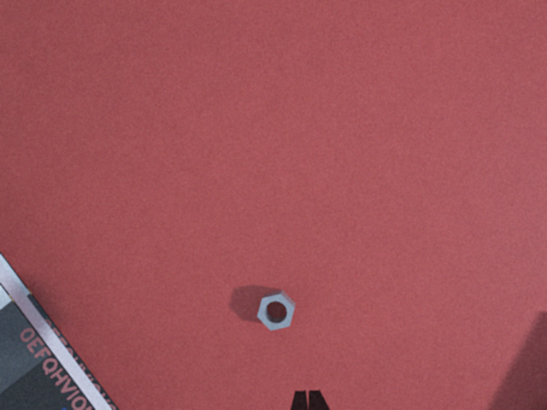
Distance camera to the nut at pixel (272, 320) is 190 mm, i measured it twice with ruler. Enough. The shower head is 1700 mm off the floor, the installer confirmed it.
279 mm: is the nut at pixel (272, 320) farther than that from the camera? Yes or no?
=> No.
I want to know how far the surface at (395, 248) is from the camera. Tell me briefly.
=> 188 mm.
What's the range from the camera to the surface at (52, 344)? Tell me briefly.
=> Depth: 199 mm.
